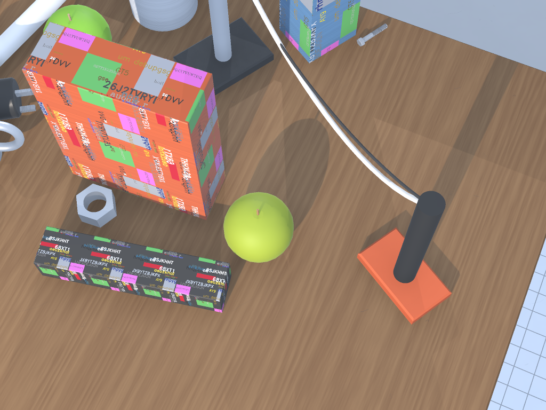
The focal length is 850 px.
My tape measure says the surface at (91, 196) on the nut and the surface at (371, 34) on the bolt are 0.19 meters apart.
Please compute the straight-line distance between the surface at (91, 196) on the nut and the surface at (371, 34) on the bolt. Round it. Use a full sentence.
A string stretched from the surface at (91, 196) on the nut to the surface at (371, 34) on the bolt would measure 0.19 meters.
